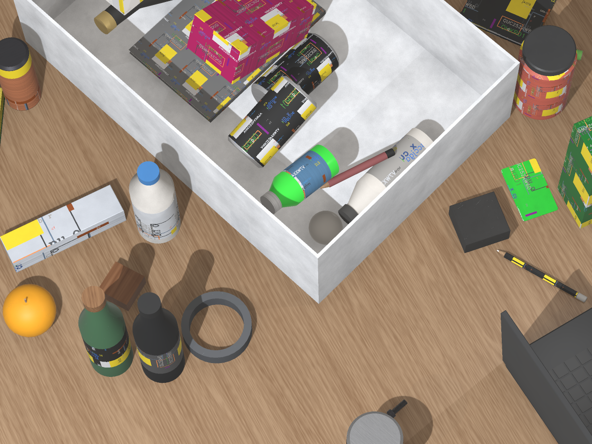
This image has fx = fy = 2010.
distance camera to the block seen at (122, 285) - 9.1 ft
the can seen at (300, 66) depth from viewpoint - 9.4 ft
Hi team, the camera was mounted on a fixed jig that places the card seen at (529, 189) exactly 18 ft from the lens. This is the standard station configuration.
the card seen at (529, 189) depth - 18 ft
